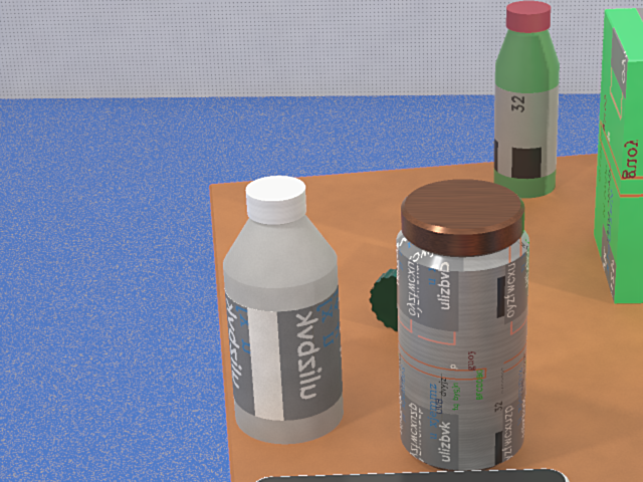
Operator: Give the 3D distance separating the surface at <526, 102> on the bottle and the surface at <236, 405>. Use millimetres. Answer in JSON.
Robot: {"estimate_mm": 335}
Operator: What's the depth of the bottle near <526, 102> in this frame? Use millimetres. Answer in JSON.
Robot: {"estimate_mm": 992}
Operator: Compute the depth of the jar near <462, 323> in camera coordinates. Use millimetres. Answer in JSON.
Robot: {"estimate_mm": 693}
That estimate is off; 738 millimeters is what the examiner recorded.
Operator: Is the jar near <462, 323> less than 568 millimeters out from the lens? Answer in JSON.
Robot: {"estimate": false}
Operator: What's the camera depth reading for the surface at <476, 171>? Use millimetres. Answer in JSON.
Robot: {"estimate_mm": 1138}
